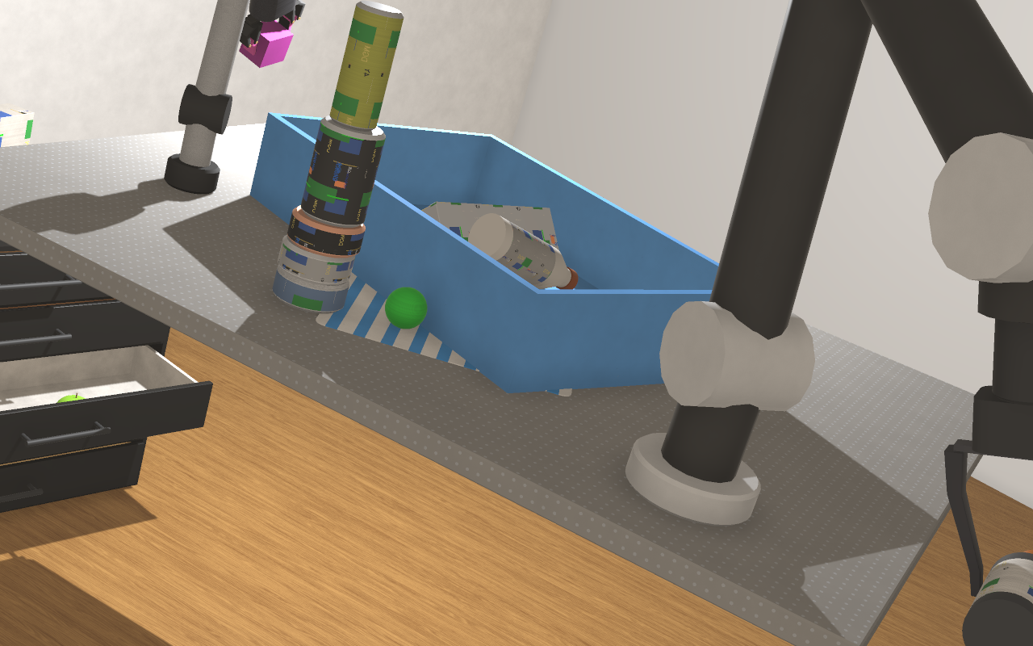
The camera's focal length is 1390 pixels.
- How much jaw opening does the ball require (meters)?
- 0.05 meters
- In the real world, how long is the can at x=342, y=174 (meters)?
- 0.11 meters
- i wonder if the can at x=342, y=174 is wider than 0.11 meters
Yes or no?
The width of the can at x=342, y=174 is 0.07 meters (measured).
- no
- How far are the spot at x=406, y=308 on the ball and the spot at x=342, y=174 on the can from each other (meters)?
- 0.17 meters
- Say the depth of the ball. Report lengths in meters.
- 1.55 meters
